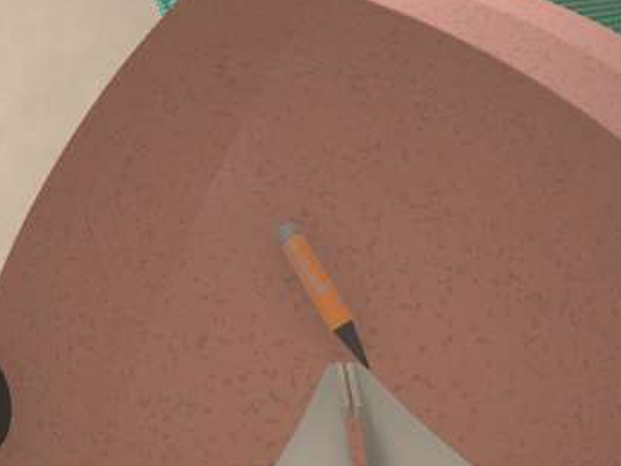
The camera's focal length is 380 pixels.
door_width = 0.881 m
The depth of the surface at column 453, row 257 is 0.257 m.
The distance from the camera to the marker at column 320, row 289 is 0.236 m.
